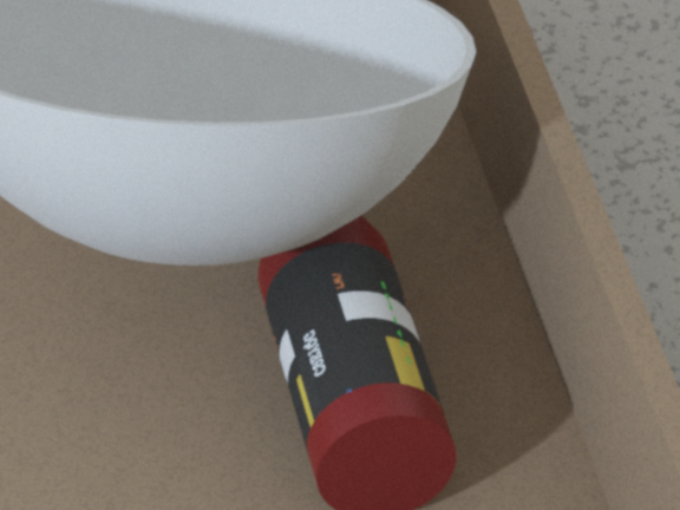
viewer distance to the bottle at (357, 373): 108.2 cm
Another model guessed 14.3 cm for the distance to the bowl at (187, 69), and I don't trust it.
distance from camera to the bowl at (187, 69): 118.9 cm
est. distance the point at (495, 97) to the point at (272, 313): 12.2 cm
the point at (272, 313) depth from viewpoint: 112.9 cm
